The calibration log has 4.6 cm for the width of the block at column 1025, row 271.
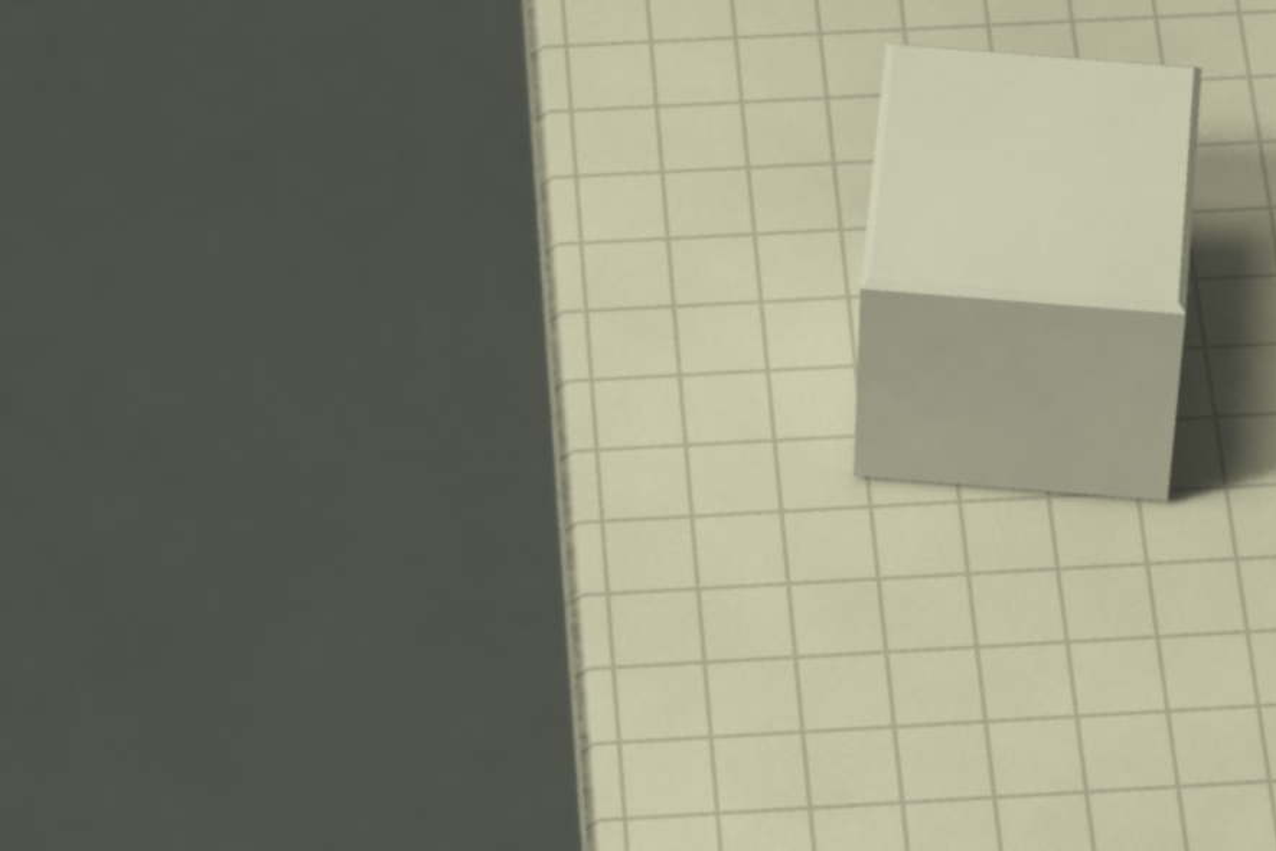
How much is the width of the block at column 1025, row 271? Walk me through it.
Actual span ≈ 4.6 cm (as stated)
So the width is 4.6 cm.
